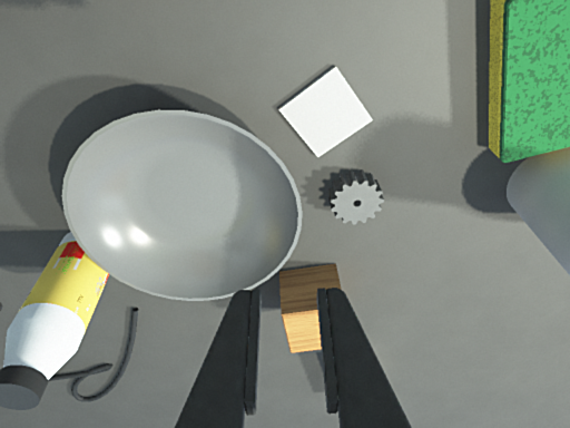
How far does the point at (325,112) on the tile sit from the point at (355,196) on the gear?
72 millimeters
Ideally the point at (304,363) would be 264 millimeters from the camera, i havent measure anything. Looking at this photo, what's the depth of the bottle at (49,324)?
281 millimeters
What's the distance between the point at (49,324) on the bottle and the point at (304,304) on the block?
192 millimeters
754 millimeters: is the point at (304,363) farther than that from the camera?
No
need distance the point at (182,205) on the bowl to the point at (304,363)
256 millimeters
